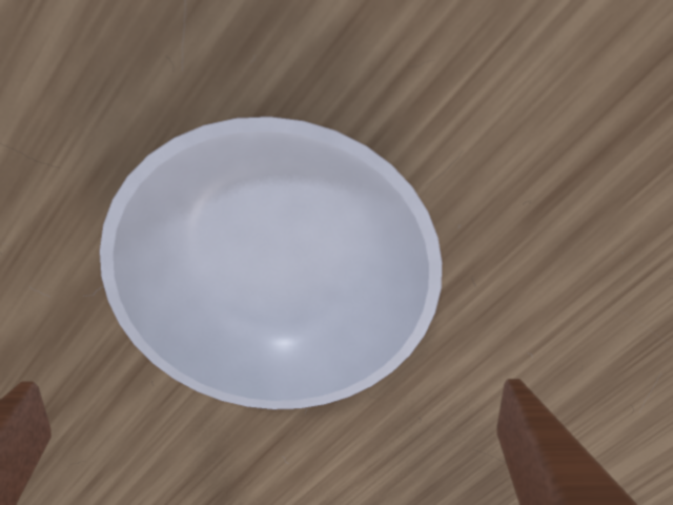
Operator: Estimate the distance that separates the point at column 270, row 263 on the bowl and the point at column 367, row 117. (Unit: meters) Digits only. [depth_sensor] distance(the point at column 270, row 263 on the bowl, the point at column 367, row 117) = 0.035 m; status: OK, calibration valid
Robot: 0.035
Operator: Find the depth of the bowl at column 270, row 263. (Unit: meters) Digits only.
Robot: 0.126
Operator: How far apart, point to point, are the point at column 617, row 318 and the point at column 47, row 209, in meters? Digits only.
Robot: 0.121
